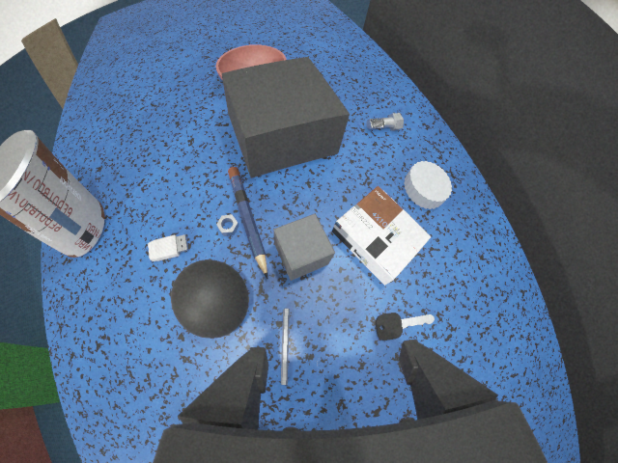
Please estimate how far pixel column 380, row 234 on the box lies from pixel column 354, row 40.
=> 0.355 m
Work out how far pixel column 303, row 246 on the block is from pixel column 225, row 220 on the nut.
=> 0.08 m
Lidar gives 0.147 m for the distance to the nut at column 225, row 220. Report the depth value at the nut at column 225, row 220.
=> 0.147 m
